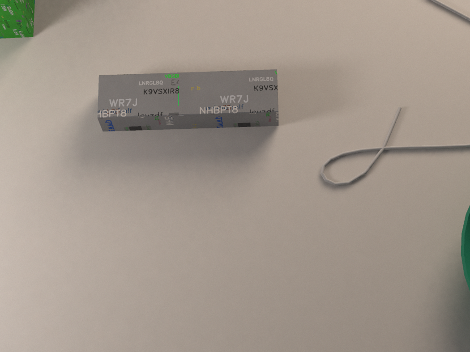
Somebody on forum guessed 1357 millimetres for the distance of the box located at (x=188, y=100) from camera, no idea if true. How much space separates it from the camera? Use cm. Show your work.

Real size: about 18.9 cm
Edges: (98, 103), (277, 97)
Apparent size = sqrt((277 - 98)^2 + (103 - 97)^2) = 179 px
Focal length: about 1010 px
Depth = focal length * real size / apparent size = 1010 * 18.9 / 179 = 106.6 cm
